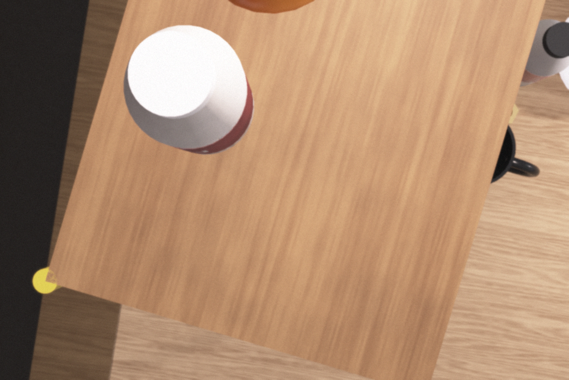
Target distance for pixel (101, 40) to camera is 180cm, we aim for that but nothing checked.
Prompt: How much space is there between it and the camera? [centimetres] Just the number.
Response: 188.7

